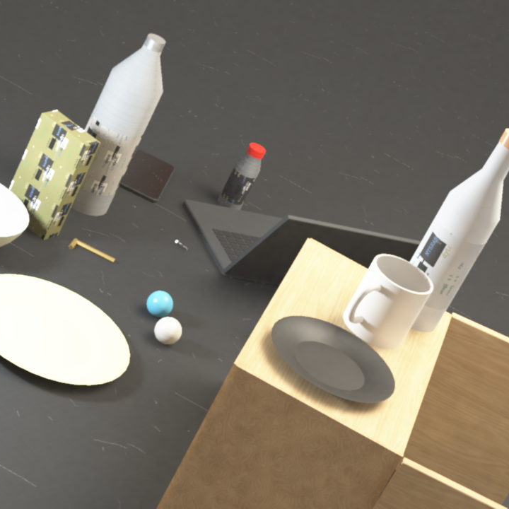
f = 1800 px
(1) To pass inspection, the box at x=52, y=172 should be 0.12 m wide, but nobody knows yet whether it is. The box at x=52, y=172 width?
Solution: 0.1 m
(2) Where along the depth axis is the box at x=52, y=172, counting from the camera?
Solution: 2.75 m
